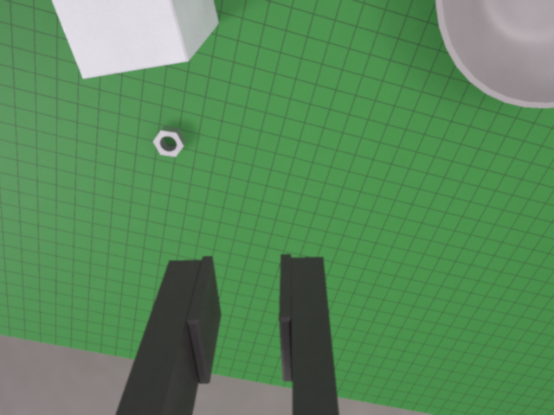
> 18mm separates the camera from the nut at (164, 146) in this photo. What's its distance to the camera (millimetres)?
That 18mm doesn't fit this picture. I'd estimate 294mm.
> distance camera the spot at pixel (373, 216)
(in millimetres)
Around 319mm
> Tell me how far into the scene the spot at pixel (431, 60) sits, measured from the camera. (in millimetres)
Around 263mm
